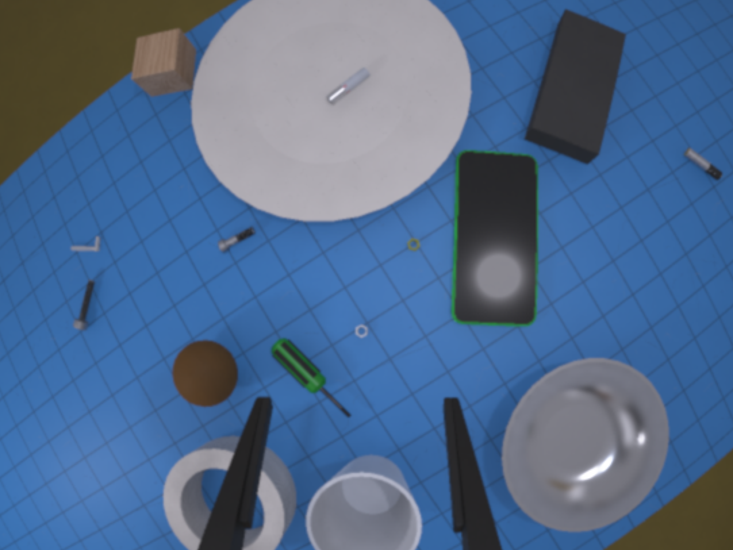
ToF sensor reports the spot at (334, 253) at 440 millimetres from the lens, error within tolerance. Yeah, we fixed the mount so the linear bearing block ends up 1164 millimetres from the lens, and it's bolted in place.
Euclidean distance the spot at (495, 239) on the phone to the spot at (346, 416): 200 millimetres
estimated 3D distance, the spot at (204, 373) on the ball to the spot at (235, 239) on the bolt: 123 millimetres
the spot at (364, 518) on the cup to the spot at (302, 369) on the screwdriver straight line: 143 millimetres
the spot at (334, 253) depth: 440 millimetres
